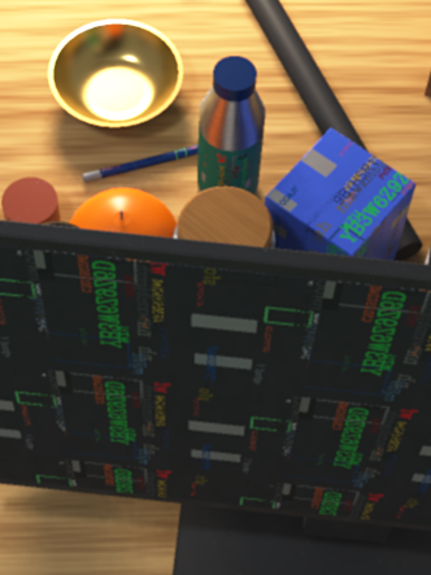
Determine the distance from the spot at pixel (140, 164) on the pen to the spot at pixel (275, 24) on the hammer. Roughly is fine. That's roughly 0.17m.
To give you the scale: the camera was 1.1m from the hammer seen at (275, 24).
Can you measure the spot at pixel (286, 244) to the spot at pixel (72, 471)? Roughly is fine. It comes to 0.23m.
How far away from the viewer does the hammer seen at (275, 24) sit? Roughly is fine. I'll go with the given 1.1m.
